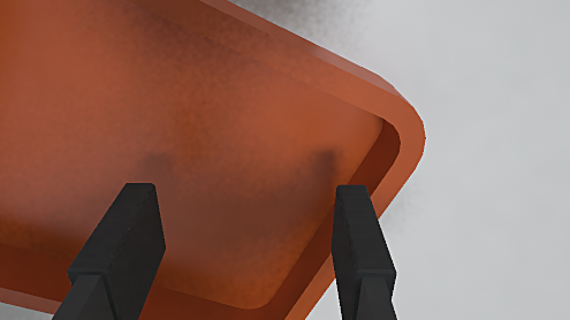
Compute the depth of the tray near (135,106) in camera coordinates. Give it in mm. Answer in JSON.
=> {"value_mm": 121}
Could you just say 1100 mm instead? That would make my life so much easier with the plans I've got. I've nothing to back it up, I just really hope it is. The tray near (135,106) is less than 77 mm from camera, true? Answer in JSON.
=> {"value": false}
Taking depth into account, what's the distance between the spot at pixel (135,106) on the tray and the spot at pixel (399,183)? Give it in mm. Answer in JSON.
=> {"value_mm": 89}
